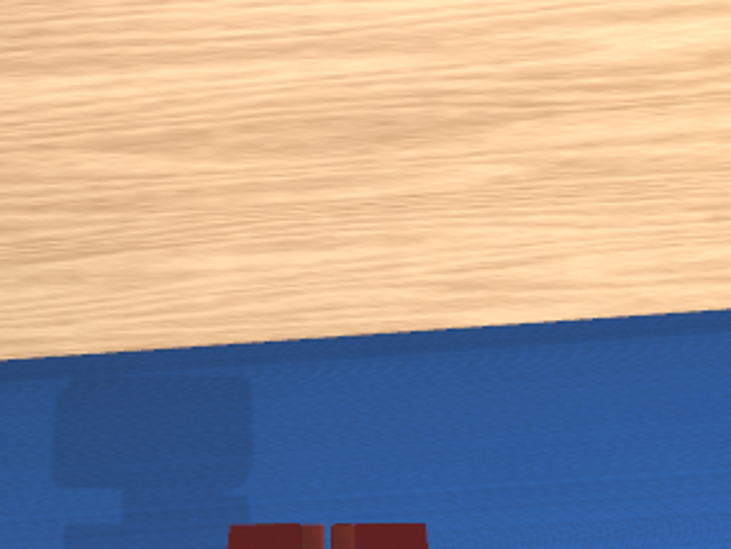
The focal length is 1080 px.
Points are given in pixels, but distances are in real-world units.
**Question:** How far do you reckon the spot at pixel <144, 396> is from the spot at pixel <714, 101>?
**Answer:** Approximately 647 mm

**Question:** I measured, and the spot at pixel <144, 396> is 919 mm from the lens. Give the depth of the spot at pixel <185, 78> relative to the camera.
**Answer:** Approximately 361 mm

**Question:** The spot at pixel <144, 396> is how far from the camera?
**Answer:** 919 mm

